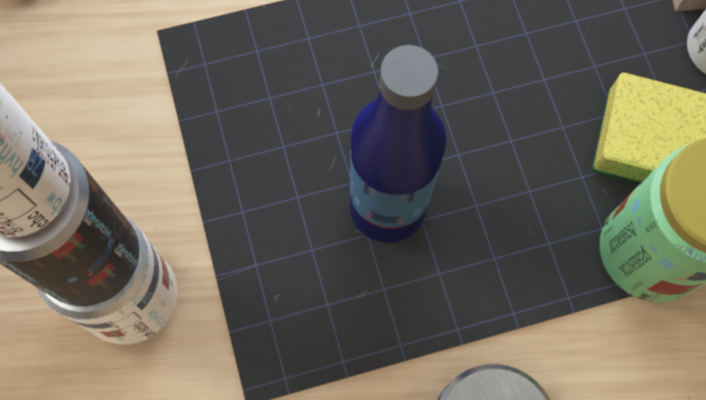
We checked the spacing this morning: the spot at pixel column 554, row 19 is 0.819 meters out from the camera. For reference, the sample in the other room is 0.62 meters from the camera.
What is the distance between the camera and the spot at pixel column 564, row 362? Roughly 0.72 meters
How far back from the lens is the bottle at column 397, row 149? Roughly 0.572 meters
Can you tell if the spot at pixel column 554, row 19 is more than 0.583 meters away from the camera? Yes
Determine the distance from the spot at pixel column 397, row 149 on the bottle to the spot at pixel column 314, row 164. Roughly 0.208 meters
